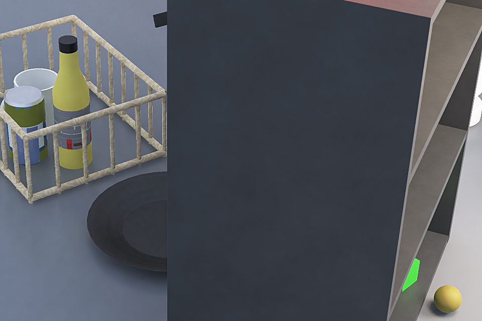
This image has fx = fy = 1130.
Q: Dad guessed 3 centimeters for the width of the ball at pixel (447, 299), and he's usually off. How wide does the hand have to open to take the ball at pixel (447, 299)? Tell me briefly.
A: Looks like 4 centimeters.
